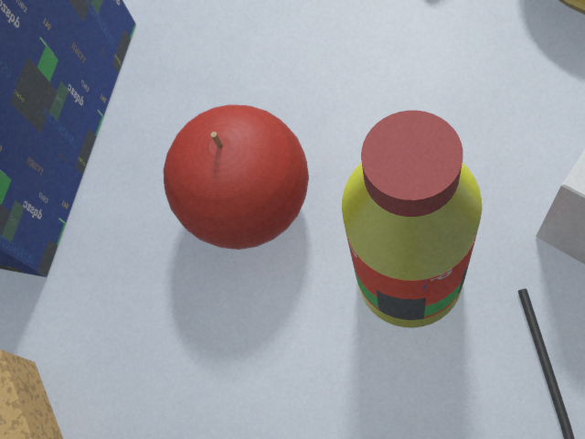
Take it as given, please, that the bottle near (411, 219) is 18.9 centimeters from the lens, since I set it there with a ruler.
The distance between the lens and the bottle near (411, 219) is 18.9 centimeters.
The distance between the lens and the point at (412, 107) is 31 centimeters.
